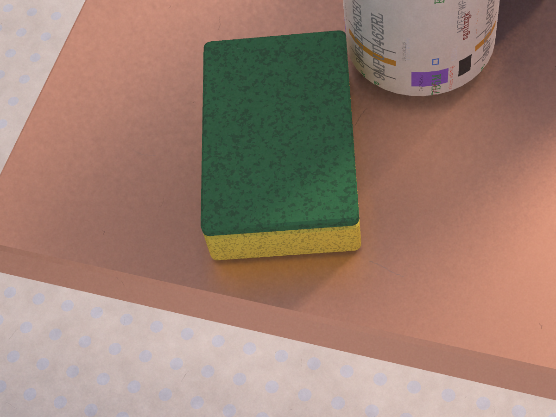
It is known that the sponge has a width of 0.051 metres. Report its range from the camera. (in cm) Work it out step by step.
Real size = 5.1 cm (from the question)
Edges: (202, 151), (353, 140)
Apparent size = sqrt((353 - 202)**2 + (151 - 140)**2) = 151 px
Focal length ~ 1050 px
Depth = focal length * real size / apparent size = 1050 * 5.1 / 151 = 35.5 cm
